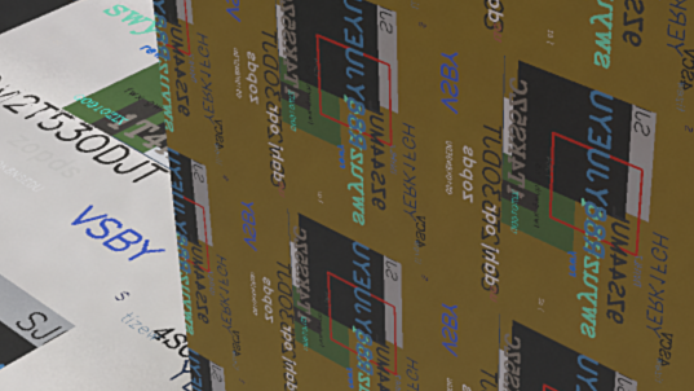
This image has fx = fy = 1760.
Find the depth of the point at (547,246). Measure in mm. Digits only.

320

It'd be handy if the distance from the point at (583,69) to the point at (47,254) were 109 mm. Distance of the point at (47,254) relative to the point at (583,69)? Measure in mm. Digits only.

296

